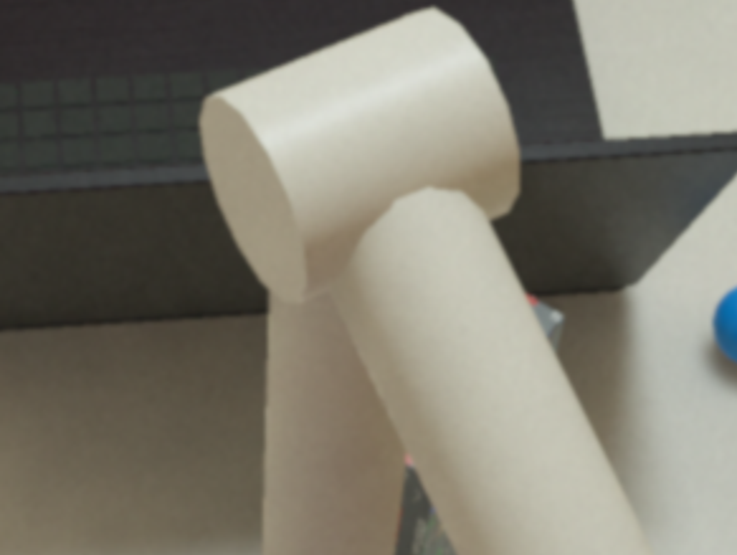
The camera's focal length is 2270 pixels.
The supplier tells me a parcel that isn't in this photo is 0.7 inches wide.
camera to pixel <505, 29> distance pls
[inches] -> 47 inches
